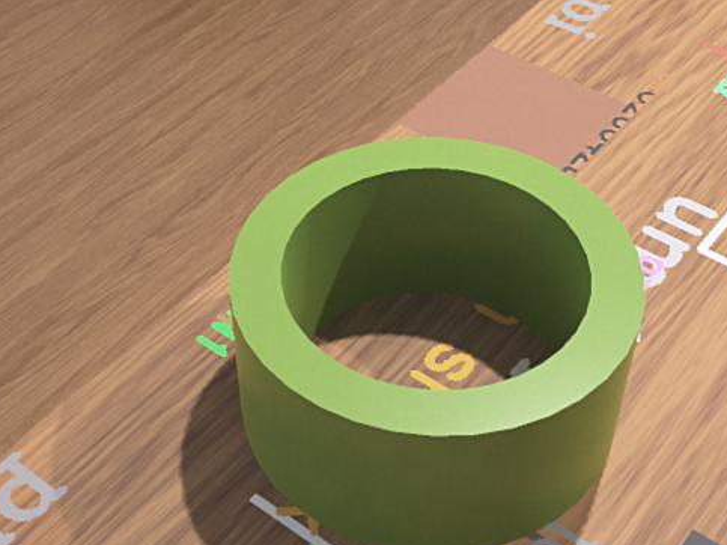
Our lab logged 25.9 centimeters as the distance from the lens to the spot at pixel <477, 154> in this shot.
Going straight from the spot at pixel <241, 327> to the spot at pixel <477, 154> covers 6.6 centimeters.
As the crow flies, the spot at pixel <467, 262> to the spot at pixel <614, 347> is 5.7 centimeters.
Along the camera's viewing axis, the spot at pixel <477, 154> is 25.9 centimeters out.
